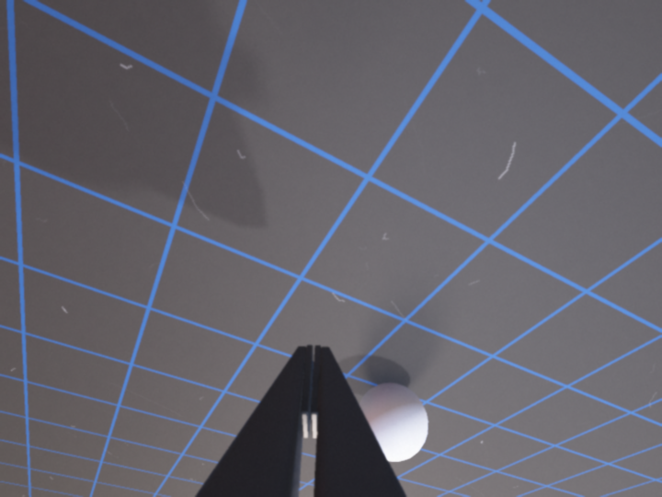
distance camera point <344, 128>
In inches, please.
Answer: 4.6
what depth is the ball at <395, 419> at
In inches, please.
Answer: 7.2
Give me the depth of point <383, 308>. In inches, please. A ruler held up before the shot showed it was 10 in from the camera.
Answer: 10
